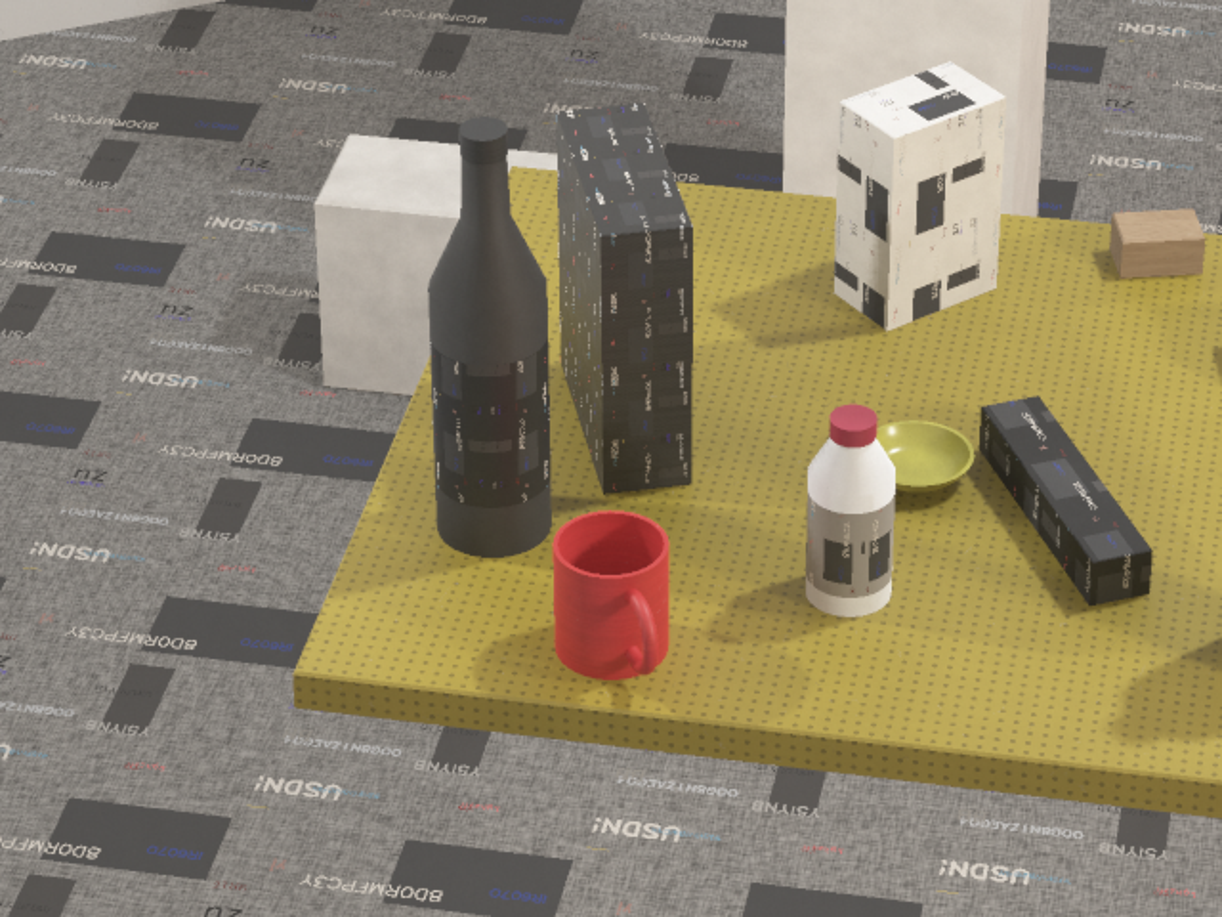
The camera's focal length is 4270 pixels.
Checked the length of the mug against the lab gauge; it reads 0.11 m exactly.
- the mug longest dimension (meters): 0.11
